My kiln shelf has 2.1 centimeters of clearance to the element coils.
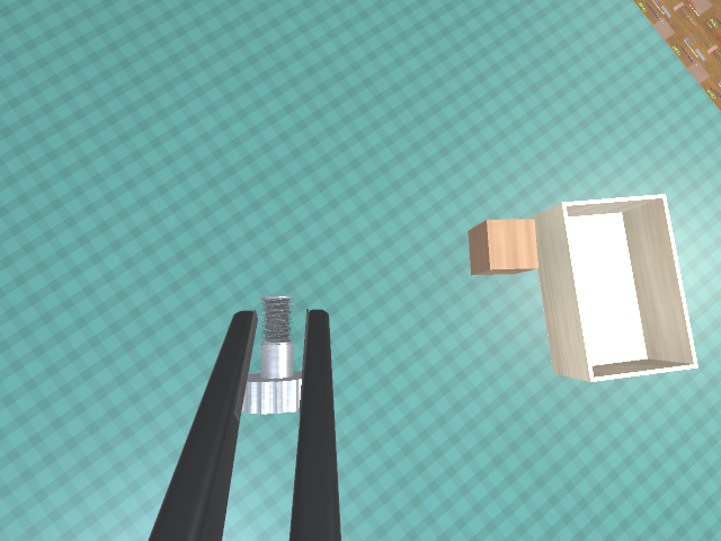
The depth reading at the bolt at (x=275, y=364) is 23.9 centimeters.
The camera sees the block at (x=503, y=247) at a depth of 26.2 centimeters.
